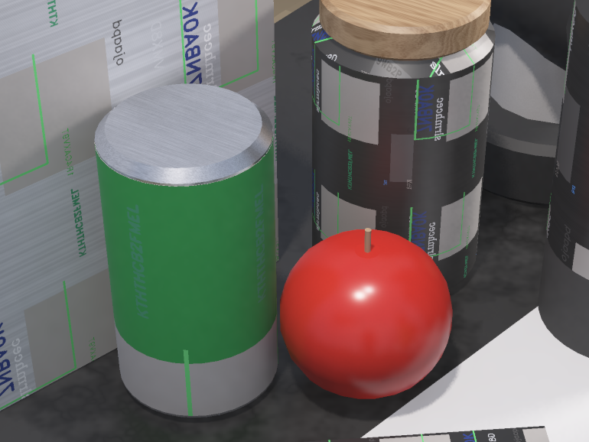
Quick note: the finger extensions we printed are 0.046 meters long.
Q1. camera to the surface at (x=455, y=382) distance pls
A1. 0.6 meters.

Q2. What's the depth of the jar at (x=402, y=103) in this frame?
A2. 0.578 meters.

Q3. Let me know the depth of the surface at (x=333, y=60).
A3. 0.582 meters.

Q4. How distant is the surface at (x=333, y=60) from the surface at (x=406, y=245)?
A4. 0.08 meters.

